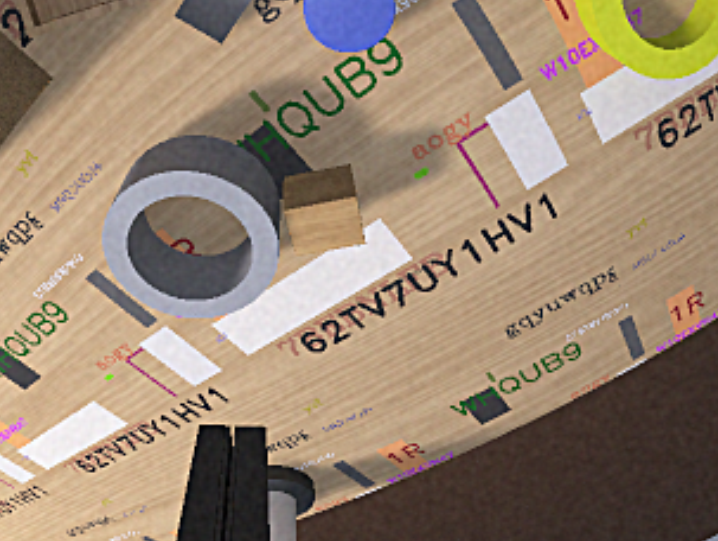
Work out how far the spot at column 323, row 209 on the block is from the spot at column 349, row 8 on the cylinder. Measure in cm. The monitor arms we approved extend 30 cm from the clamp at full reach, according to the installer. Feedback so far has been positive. about 11.3 cm
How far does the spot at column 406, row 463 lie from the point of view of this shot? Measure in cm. about 56.1 cm
